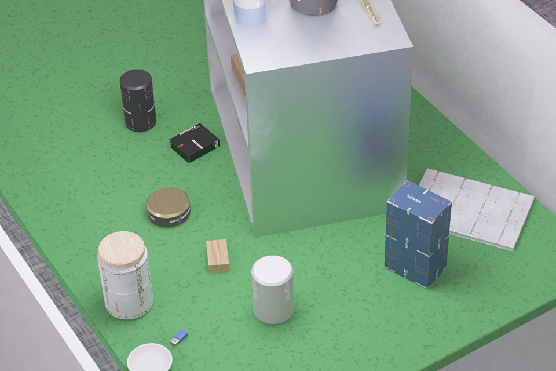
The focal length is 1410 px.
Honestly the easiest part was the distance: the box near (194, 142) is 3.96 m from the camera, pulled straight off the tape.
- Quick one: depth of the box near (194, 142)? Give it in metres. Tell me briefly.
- The depth is 3.96 m.
